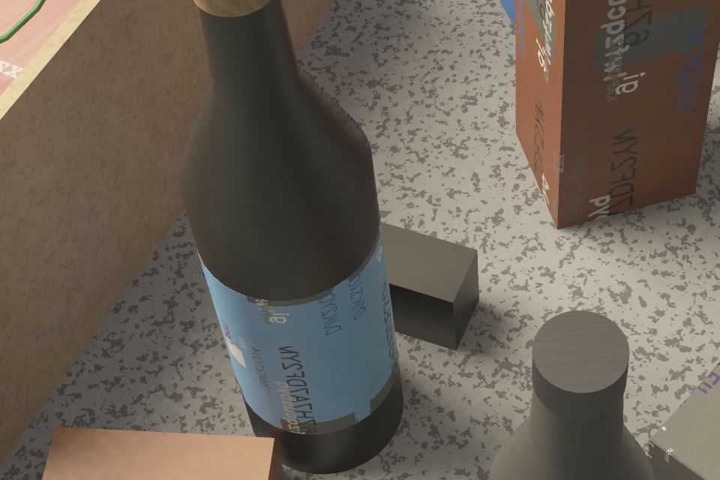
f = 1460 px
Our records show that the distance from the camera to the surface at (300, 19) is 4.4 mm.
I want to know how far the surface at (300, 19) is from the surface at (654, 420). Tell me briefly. Estimated: 314 mm.
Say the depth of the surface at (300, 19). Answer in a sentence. Roughly 844 mm. The 4.4 mm figure must have the wrong number or unit.
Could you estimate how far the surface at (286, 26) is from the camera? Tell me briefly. Approximately 499 mm.
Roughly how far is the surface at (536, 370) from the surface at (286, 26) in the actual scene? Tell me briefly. Close to 146 mm.
